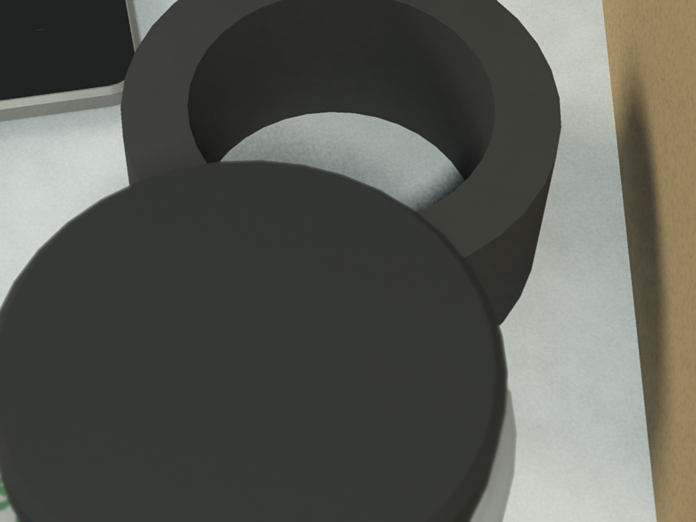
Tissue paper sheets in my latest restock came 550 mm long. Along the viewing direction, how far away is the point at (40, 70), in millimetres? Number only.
446

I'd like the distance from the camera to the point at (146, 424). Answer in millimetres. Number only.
227

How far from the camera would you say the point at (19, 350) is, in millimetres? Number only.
234

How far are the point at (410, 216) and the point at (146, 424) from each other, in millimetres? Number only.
55

